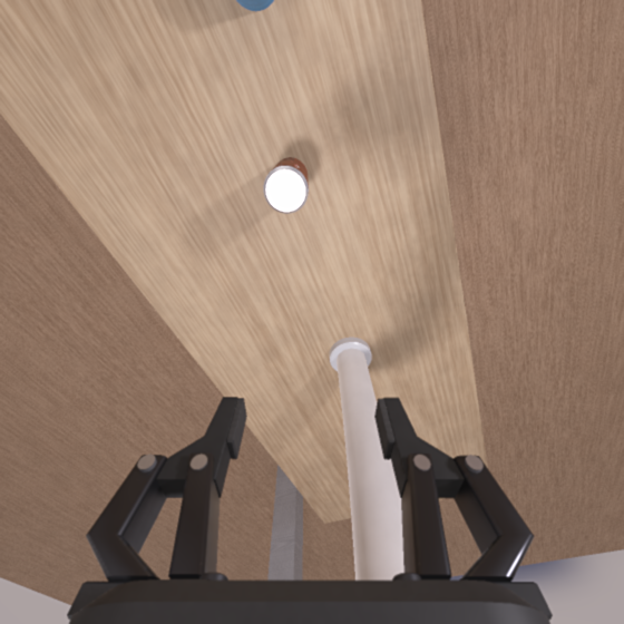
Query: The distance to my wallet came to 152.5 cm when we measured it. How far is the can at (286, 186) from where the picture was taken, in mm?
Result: The depth is 343 millimeters.
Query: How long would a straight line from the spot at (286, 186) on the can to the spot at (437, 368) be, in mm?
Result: Close to 532 millimeters.
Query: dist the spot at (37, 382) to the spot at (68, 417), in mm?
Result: About 301 millimeters, straight-line.
